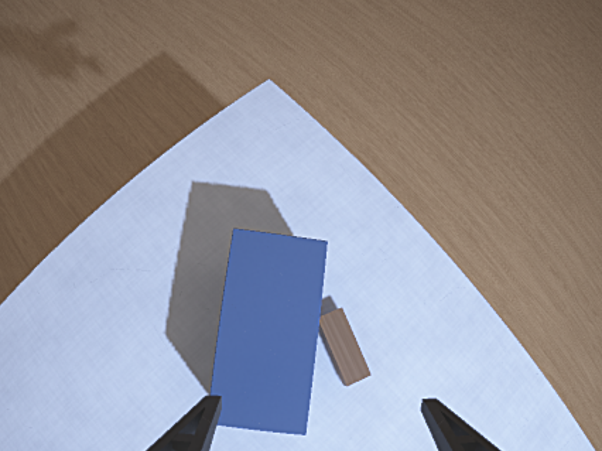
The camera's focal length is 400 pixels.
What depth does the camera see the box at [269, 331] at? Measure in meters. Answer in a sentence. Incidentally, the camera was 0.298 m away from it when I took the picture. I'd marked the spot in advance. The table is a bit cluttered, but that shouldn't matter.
The depth is 0.298 m.
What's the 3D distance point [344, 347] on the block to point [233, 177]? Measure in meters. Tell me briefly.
0.218 m
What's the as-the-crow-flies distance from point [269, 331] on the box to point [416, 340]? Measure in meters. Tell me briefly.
Straight line: 0.187 m.
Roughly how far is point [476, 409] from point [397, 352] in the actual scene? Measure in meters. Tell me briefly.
0.122 m
